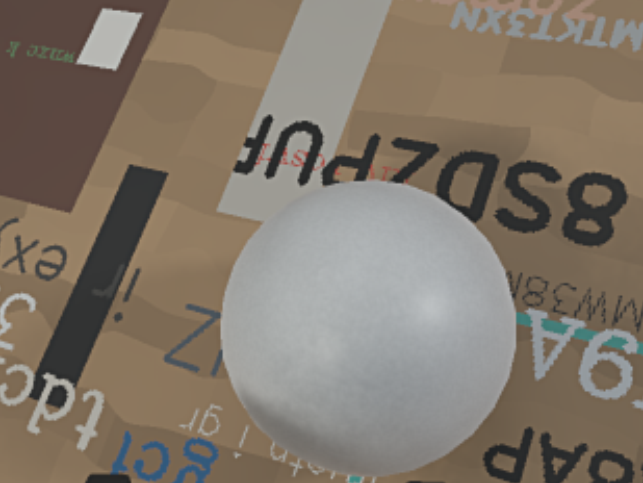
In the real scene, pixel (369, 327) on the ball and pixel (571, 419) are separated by 6.2 cm, point to point.
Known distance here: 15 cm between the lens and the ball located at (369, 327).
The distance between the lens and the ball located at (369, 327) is 15 cm.
